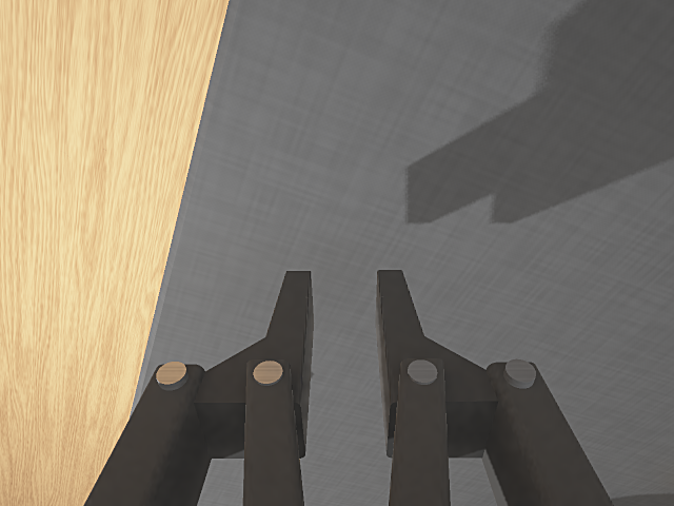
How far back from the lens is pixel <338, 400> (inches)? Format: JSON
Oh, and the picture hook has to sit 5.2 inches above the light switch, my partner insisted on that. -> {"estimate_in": 6.2}
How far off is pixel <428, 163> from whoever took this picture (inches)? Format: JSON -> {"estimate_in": 4.1}
